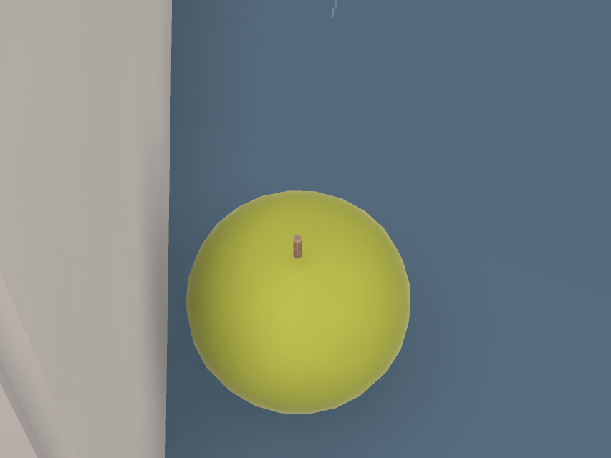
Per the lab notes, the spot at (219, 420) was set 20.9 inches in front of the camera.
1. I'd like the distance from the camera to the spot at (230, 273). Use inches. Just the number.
19.1
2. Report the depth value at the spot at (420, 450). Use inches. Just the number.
20.7
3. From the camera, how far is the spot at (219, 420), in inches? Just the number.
20.9
